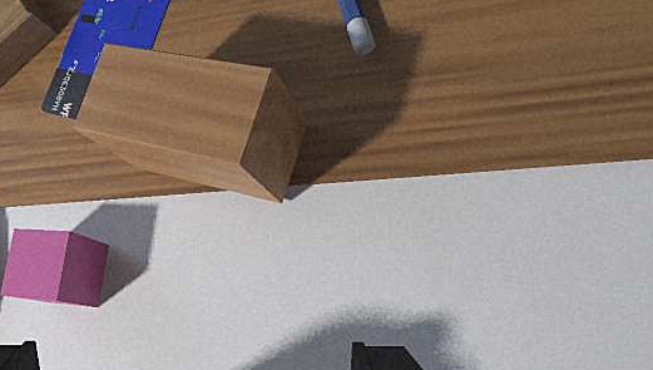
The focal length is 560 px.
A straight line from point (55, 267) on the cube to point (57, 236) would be 1.4 cm long.
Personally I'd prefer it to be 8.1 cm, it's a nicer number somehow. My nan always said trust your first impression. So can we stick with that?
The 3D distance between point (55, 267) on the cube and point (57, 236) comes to 1.4 cm.
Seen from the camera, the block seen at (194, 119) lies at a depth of 20.6 cm.
